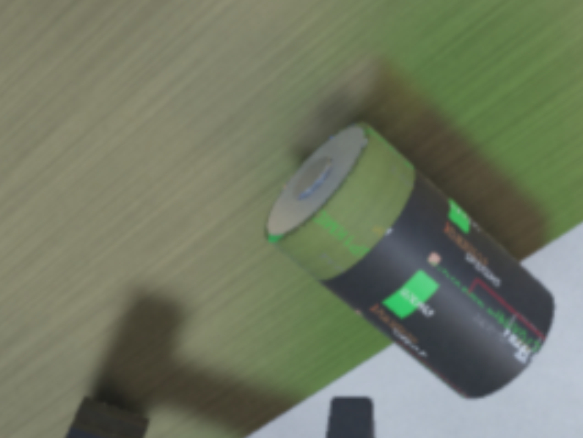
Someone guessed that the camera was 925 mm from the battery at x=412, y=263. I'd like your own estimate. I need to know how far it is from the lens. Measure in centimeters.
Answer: 22.9cm
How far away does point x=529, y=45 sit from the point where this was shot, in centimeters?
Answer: 22.8cm
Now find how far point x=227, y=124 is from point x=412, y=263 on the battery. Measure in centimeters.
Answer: 5.5cm
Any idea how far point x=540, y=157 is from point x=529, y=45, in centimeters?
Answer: 2.8cm
